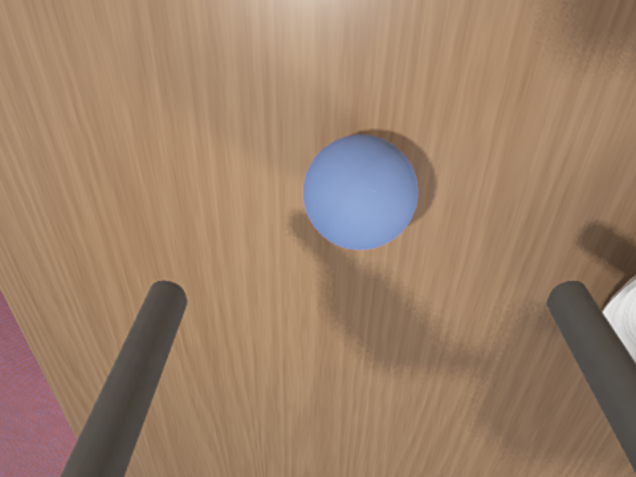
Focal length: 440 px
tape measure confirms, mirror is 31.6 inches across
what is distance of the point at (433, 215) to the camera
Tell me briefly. Approximately 8.1 inches.
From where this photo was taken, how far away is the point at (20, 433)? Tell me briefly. Around 89.6 inches.
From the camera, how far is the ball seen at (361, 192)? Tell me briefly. Depth: 6.2 inches.
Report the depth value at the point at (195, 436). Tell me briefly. Looks like 14.1 inches.
